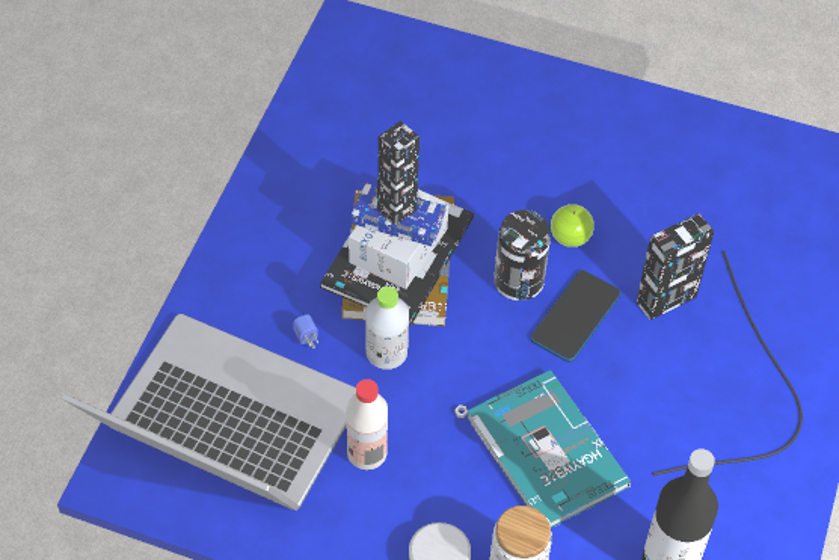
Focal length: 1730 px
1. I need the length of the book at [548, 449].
Roughly 0.21 m.
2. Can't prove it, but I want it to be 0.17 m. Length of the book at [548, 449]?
Roughly 0.21 m.
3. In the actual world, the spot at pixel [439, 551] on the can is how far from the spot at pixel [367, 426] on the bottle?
Roughly 0.2 m.
